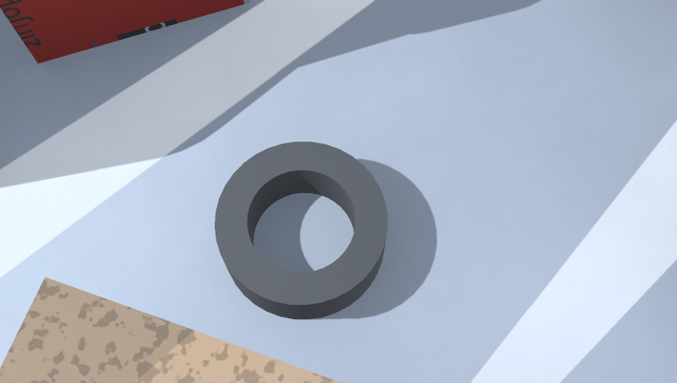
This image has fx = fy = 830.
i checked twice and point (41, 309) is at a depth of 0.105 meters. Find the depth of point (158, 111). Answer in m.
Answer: 0.221 meters
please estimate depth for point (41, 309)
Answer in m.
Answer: 0.105 meters
